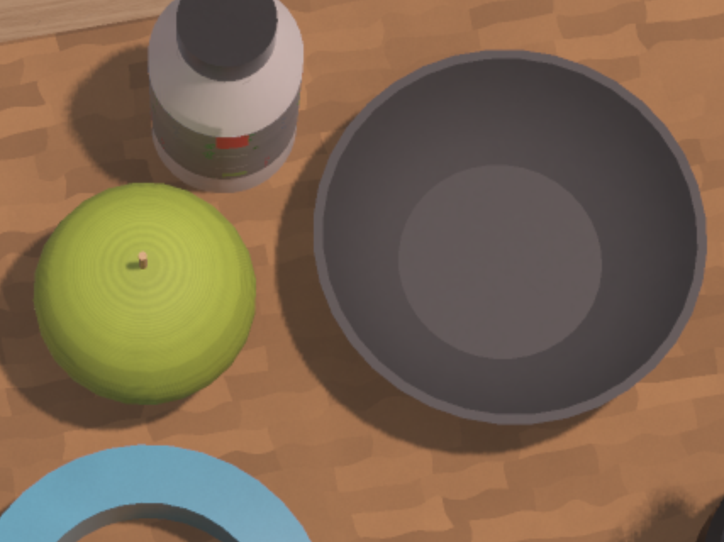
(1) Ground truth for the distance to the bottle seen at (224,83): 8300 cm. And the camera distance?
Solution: Roughly 90.3 cm. The 8300 cm figure must have the wrong number or unit.
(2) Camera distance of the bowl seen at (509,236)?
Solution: Approx. 97.6 cm.
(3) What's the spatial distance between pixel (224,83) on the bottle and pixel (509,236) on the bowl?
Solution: Approx. 12.2 cm.
